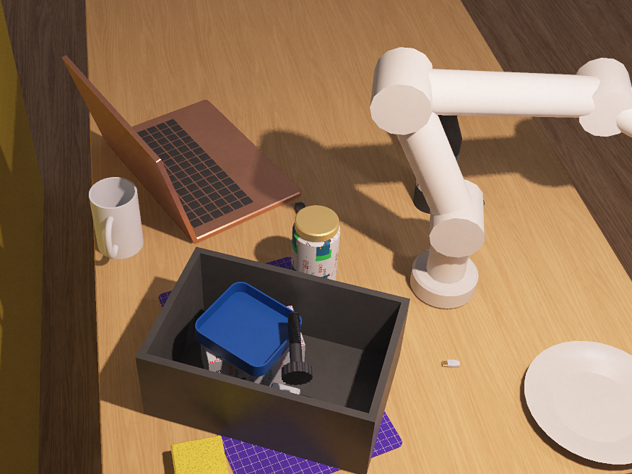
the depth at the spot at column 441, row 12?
191.9 cm

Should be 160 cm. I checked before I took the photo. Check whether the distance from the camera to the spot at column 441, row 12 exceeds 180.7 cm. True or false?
False

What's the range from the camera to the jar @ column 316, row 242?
102.4 cm

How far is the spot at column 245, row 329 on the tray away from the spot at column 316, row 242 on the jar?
13.5 cm

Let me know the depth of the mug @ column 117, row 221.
108.6 cm

